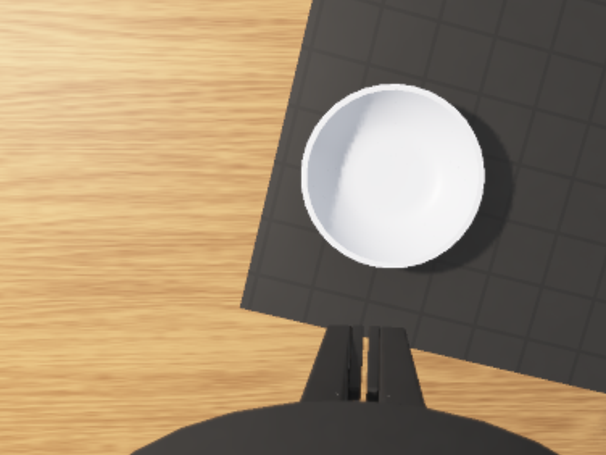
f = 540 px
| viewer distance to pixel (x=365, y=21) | 30.2cm |
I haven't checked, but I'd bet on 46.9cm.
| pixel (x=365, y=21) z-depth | 30.2cm |
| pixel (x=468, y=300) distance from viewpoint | 31.8cm |
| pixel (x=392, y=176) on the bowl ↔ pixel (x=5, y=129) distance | 22cm |
